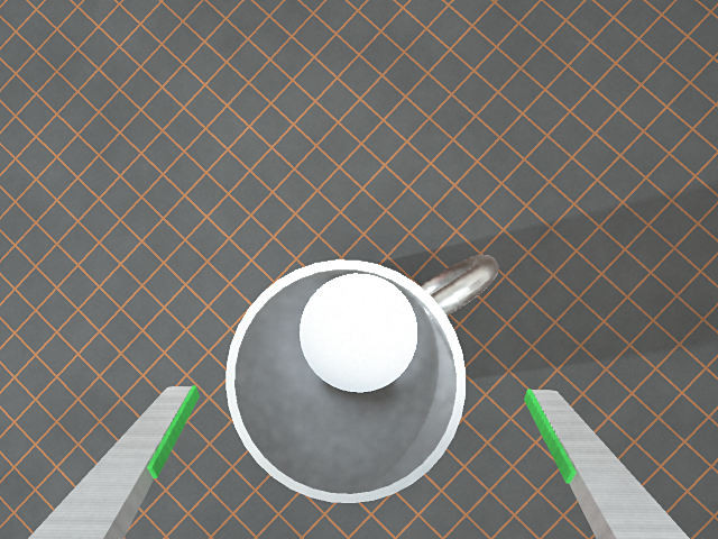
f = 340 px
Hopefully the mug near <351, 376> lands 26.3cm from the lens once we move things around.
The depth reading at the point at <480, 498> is 20.9cm.
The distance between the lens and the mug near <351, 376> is 21cm.
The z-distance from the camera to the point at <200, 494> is 21.7cm.
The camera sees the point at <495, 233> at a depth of 21.3cm.
